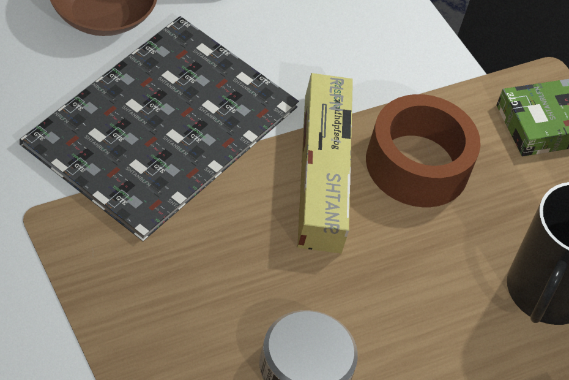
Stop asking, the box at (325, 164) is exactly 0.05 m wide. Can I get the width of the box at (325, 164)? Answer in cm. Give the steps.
Physical size ≈ 5.0 cm (your figure)
So the width is 5.0 cm.
